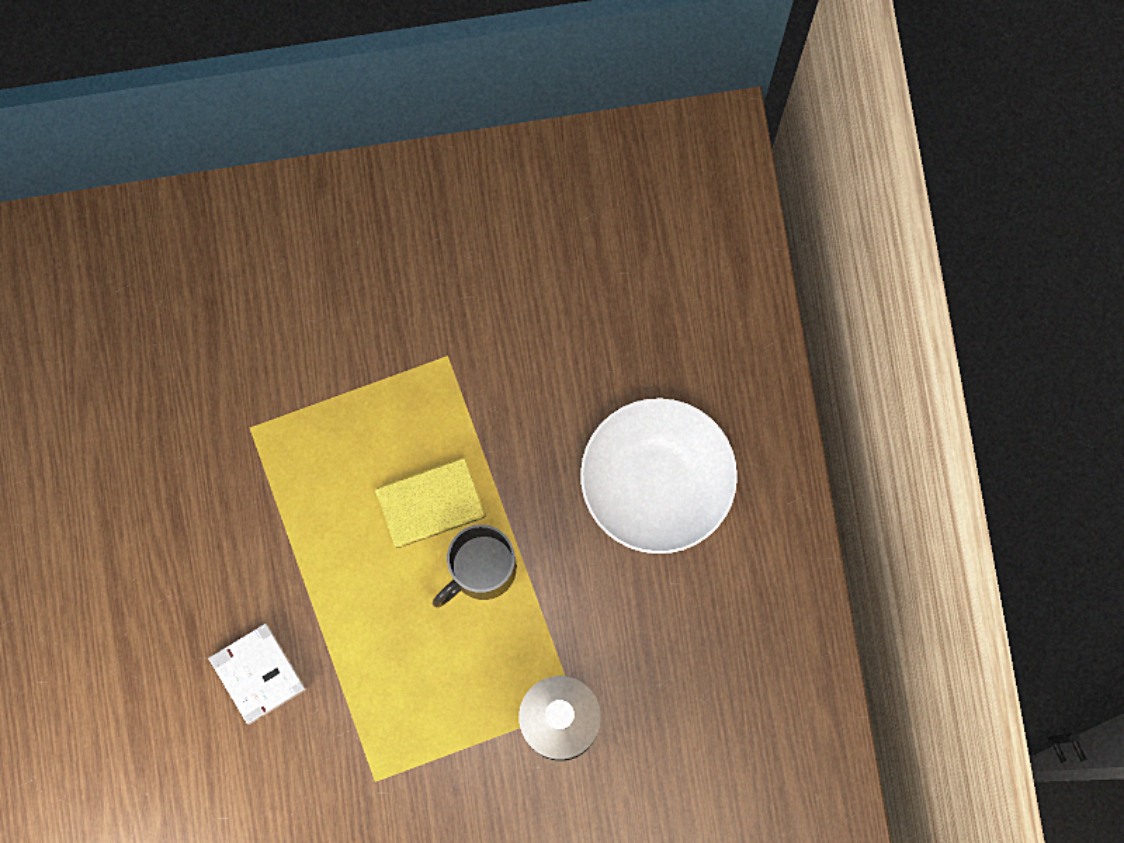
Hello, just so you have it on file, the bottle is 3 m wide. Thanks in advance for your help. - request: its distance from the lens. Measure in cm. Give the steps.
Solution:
3 m can't be right, so I'll go by the picture.
Actual span ~ 8.8 cm
Edges: (530, 688), (589, 747)
Apparent span = sqrt((589 - 530)**2 + (747 - 688)**2) = 83 px
Focal length ~ 2590 px
Depth = focal length * actual span / apparent span = 2590 * 8.8 / 83 = 274.6 cm
